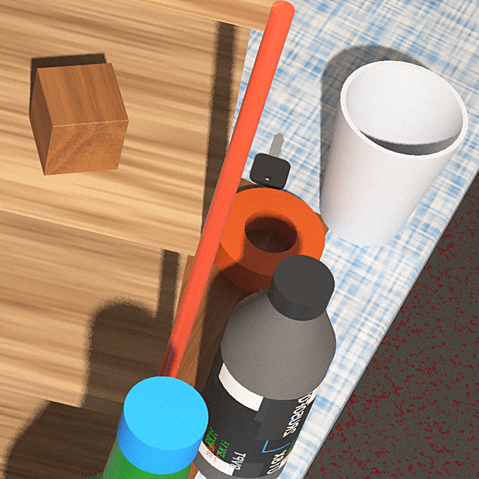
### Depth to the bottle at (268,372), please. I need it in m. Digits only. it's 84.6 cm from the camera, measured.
0.846

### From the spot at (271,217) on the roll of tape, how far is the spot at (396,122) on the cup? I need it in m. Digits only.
0.095

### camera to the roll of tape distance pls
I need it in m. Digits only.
1.037

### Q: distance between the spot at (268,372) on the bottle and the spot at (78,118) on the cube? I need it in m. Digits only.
0.225

